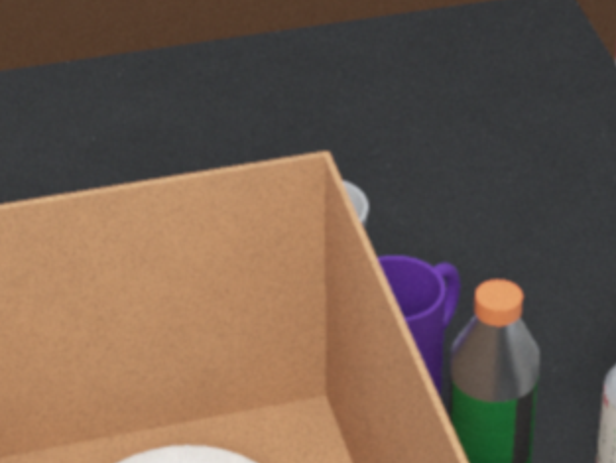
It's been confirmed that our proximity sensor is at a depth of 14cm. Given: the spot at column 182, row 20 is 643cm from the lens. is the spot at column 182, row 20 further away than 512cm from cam yes
